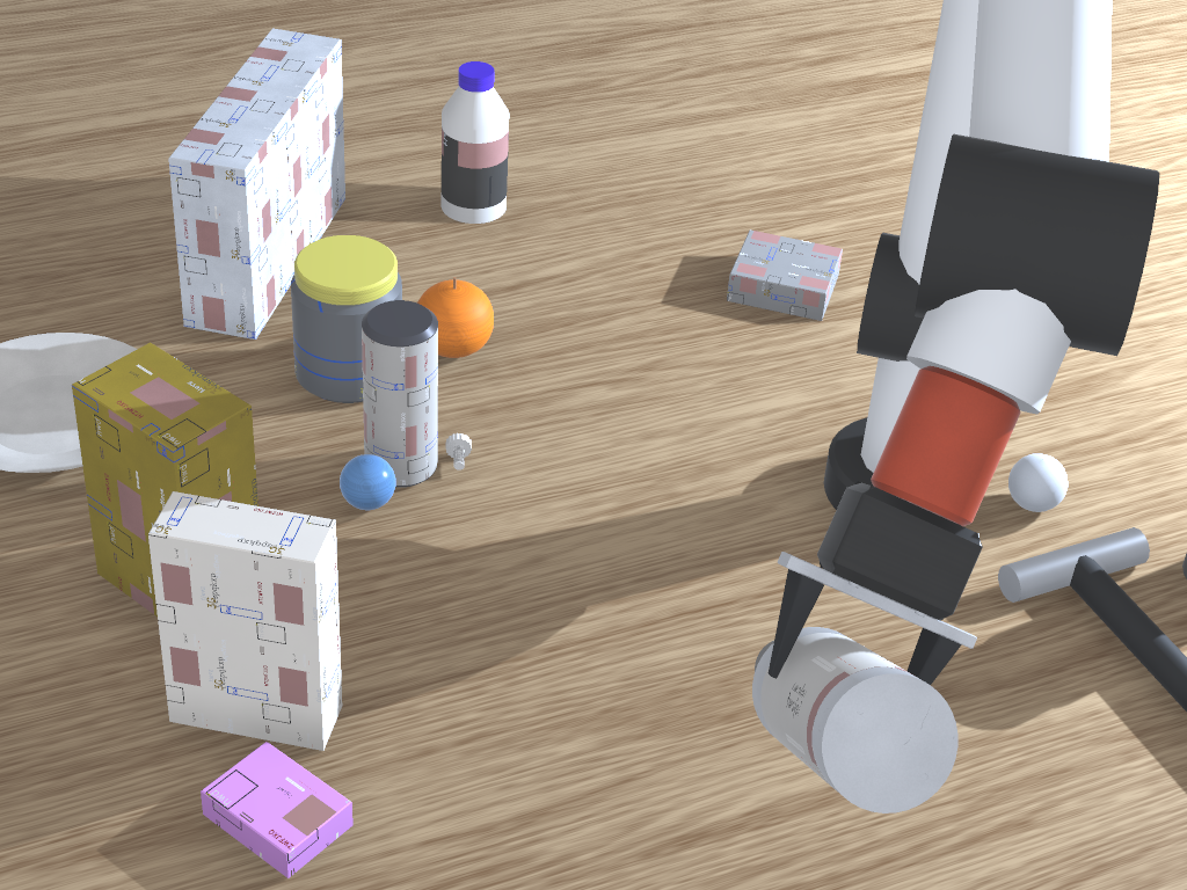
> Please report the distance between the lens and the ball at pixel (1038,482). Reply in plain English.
About 142 centimeters.
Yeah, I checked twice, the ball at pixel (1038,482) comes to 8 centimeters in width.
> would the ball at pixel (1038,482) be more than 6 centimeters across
Yes
